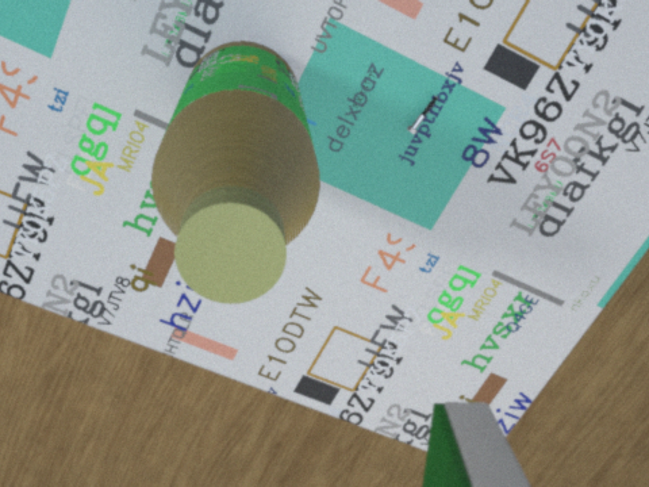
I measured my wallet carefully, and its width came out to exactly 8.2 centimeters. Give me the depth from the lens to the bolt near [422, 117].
The depth is 35.8 centimeters.

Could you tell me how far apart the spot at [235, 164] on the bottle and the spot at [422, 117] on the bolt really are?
My estimate is 17.6 centimeters.

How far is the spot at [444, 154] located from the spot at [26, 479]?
About 159 centimeters apart.

